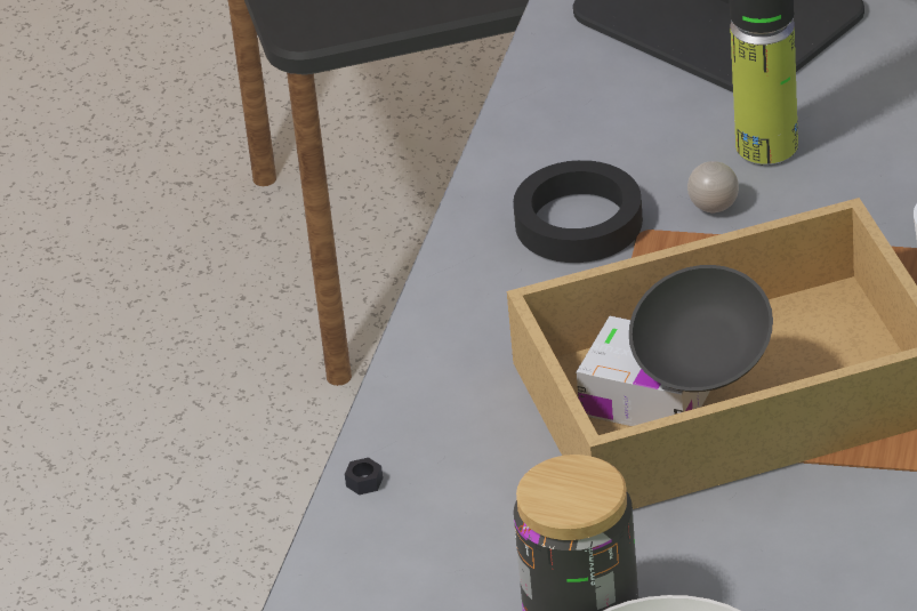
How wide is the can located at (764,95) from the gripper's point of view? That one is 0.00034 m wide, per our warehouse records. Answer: It looks closer to 0.05 m, so I'd double-check that 0.00034 m.
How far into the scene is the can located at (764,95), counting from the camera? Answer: 3.57 m
